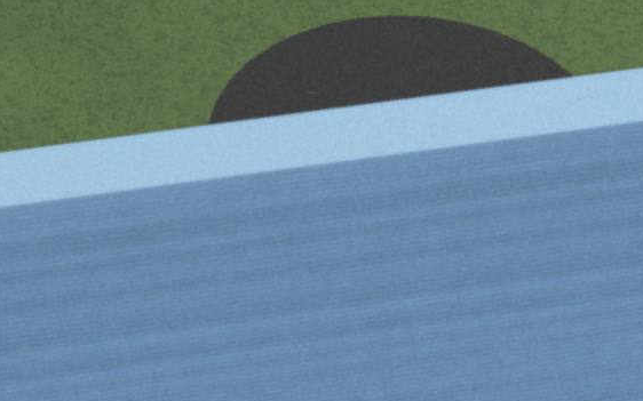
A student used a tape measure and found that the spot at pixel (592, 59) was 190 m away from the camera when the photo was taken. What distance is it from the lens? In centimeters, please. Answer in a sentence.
Roughly 193.8 centimeters. The 190 m figure must have the wrong number or unit.
